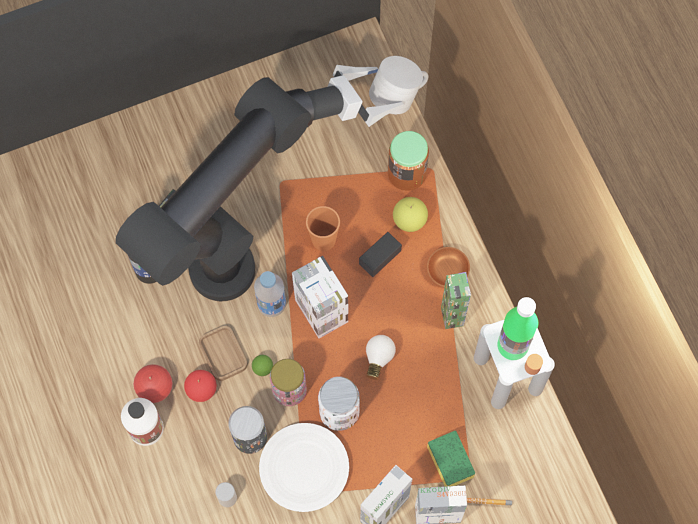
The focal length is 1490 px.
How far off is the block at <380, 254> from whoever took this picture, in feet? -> 9.8 ft
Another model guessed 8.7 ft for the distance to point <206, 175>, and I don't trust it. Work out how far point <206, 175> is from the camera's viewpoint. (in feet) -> 8.9 ft
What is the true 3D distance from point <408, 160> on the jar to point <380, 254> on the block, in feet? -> 0.6 ft
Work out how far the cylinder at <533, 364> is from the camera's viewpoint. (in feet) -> 8.9 ft
